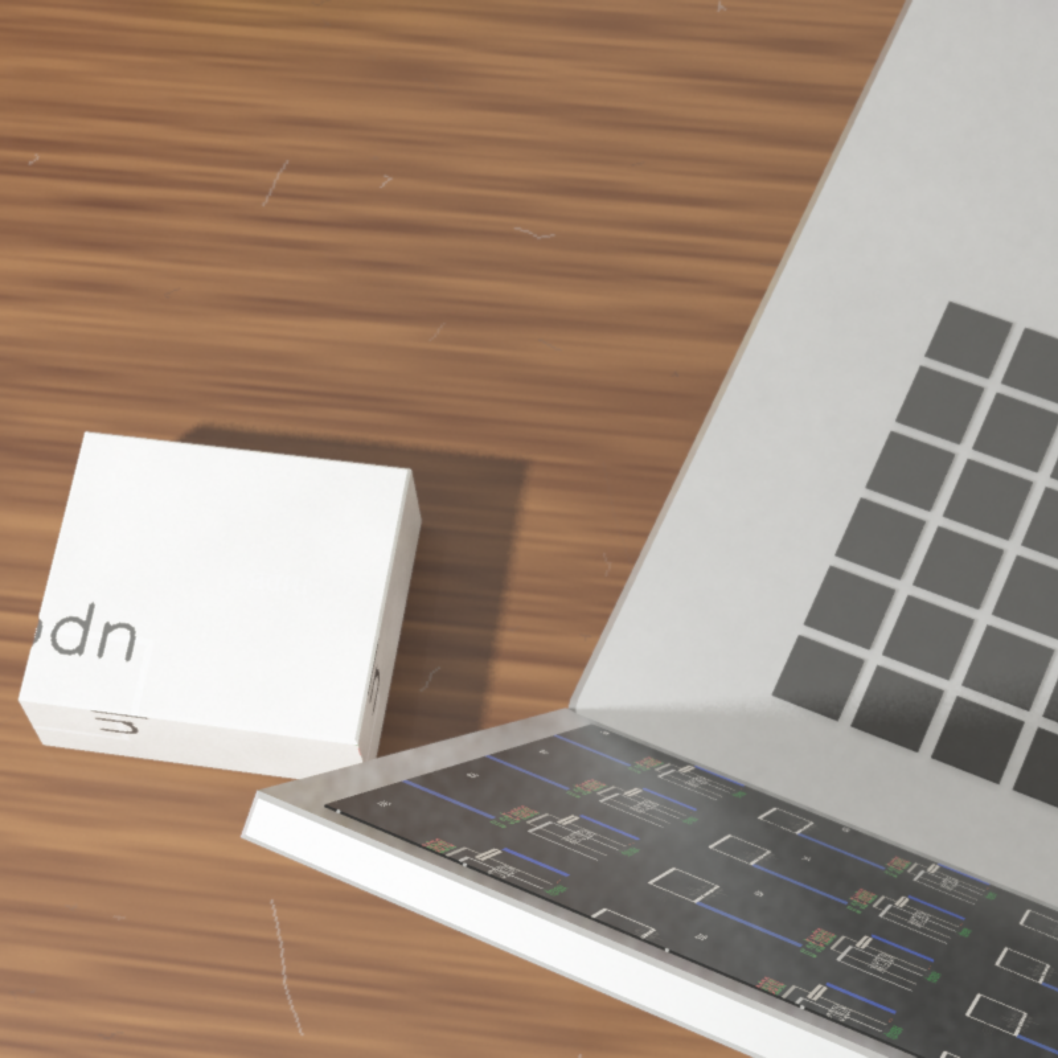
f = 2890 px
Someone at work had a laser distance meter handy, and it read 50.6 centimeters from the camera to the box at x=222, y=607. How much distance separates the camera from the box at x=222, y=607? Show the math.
Distance from the camera ≈ 50.6 cm (your figure)
So the depth is 50.6 cm.
